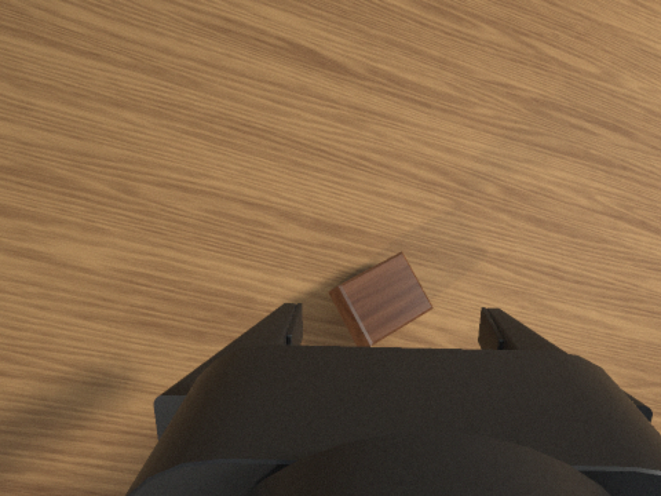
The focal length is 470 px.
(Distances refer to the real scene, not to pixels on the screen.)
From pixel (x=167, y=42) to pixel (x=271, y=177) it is 9 cm.
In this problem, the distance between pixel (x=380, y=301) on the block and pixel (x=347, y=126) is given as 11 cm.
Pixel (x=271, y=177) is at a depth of 26 cm.
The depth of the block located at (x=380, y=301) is 23 cm.
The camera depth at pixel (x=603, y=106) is 32 cm.
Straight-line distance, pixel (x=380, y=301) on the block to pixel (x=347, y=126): 11 cm.
